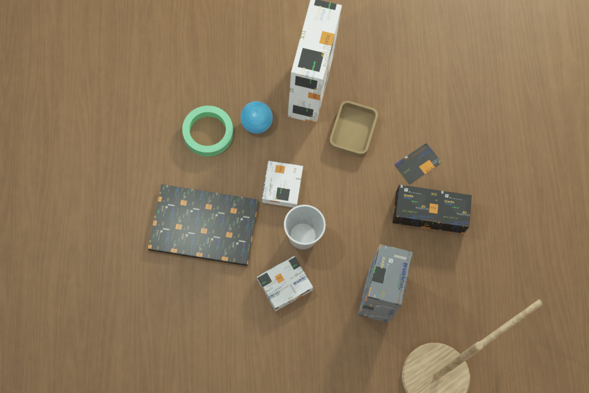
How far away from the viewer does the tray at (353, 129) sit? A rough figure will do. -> 2 metres
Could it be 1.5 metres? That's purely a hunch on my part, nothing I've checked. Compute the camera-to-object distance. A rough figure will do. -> 2 metres
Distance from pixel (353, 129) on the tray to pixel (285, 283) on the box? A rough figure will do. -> 0.4 metres
